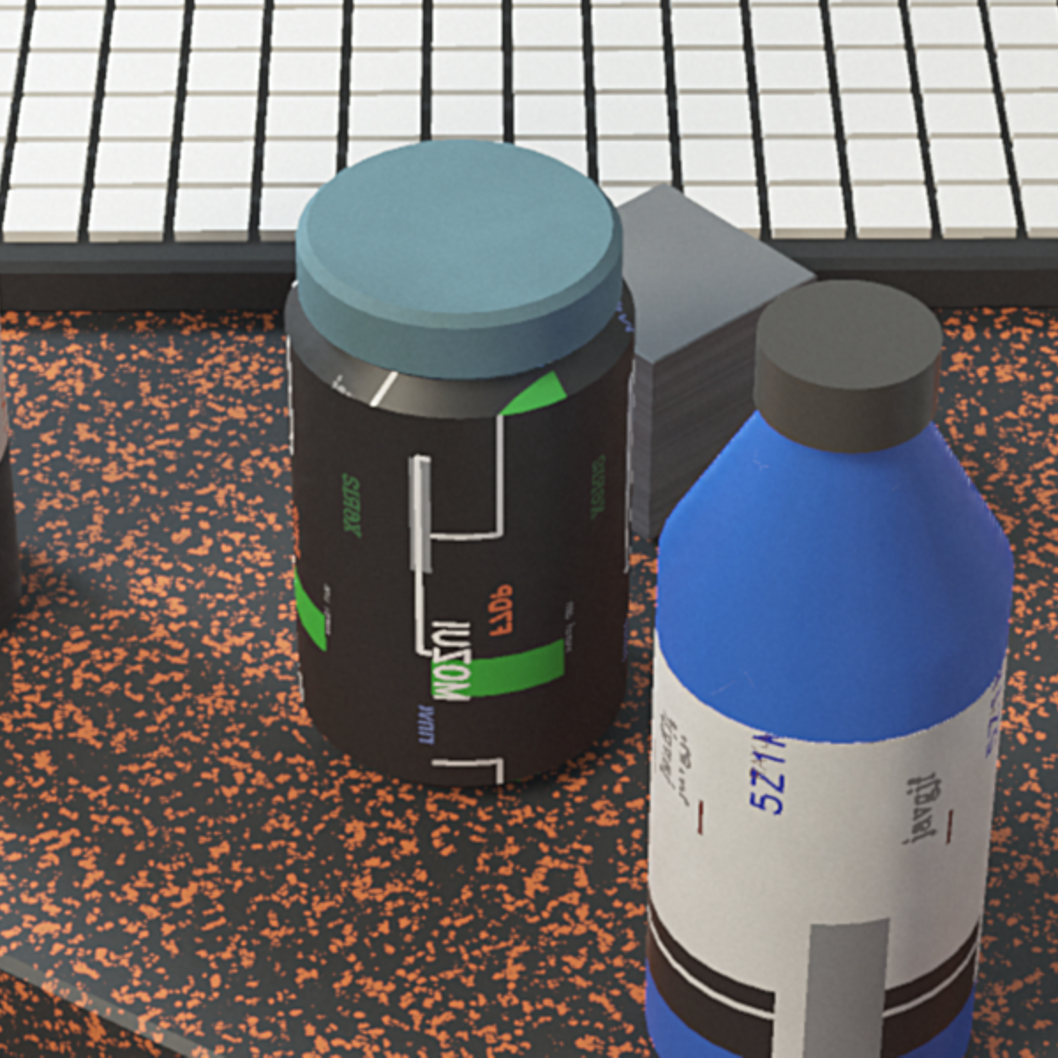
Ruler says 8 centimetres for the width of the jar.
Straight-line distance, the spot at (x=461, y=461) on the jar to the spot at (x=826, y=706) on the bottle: 13 centimetres.
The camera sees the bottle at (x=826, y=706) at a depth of 90 centimetres.
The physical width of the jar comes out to 8 centimetres.
